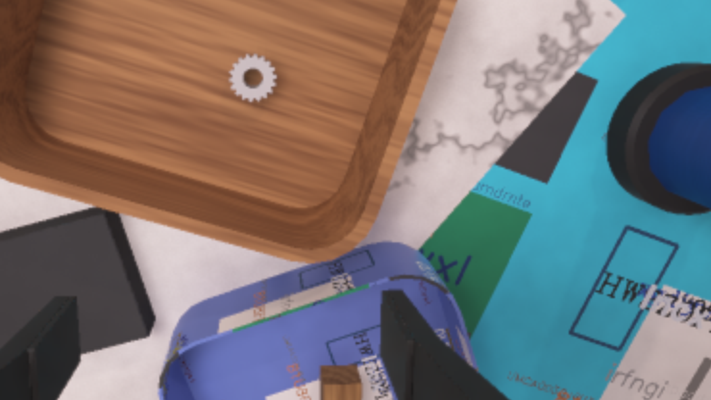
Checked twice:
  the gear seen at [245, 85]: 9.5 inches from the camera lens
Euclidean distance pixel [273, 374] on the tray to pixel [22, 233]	6 inches
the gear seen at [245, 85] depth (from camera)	9.5 inches
